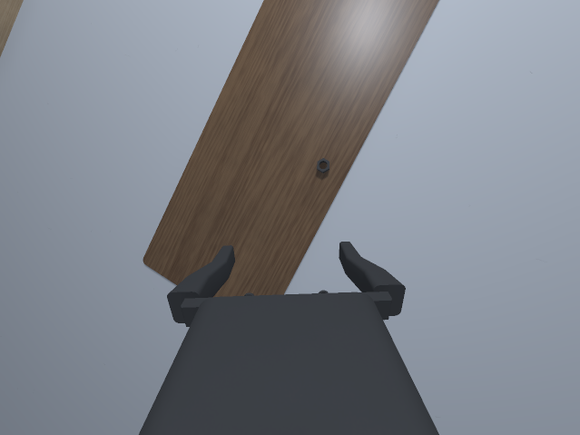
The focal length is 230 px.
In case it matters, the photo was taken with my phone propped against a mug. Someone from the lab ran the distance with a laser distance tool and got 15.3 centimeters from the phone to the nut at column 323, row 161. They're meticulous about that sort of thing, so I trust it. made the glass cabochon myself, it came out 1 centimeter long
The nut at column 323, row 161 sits 15.3 centimeters from the camera.
